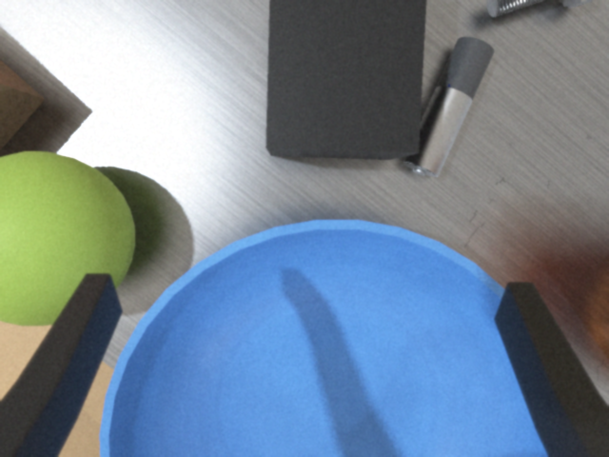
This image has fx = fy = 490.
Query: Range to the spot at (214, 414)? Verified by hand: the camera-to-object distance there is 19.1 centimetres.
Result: 19.1 centimetres
